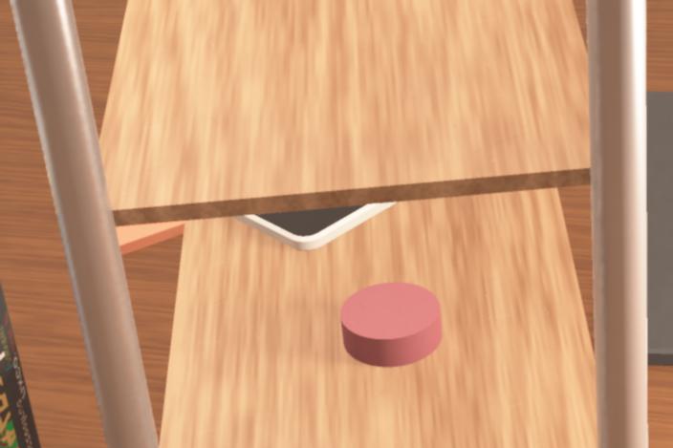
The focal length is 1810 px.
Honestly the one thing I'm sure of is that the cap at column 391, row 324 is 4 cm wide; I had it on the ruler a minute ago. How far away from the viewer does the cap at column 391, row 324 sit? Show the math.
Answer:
Real size = 4.0 cm (given)
Edges: (341, 328), (440, 320)
Apparent size = sqrt((440 - 341)^2 + (328 - 320)^2) = 99 px
Depth = focal length * real size / apparent size = 1810 * 4.0 / 99 = 73.1 cm
